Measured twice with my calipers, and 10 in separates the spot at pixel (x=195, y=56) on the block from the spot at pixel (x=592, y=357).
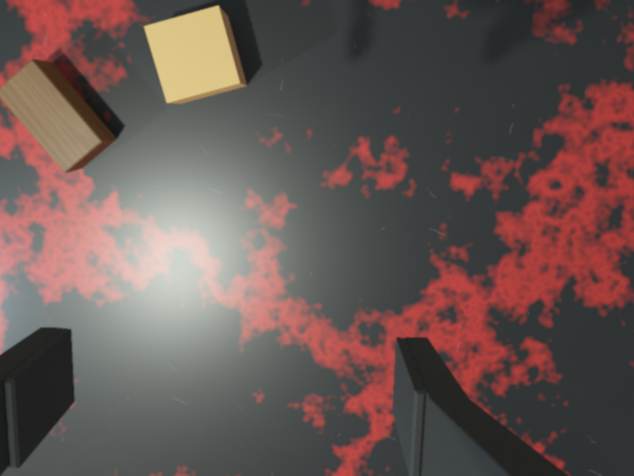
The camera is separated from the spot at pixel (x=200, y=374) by 13.8 in.
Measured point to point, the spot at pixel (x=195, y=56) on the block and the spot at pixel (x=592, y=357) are 10 in apart.
